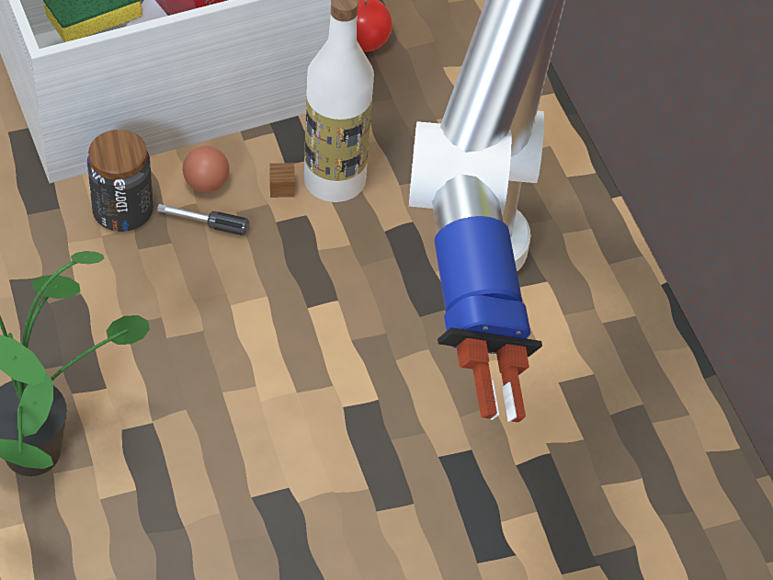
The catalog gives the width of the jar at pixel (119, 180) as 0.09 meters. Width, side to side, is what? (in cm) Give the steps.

True size = 9.0 cm (as stated)
No estimate is needed, so the answer is 9.0 cm.
